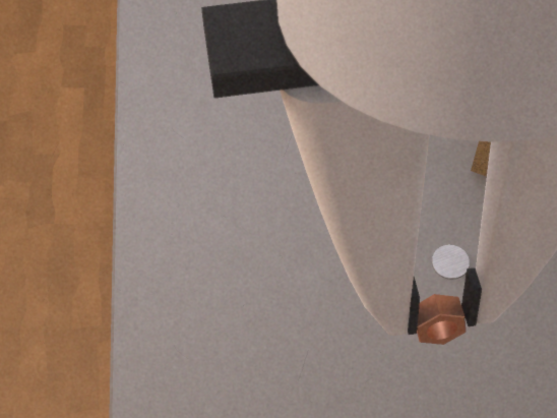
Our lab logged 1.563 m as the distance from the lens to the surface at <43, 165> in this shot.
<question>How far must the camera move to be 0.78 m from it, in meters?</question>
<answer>That would be 0.783 m.</answer>
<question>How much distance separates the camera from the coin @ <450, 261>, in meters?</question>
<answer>That's 0.665 m.</answer>
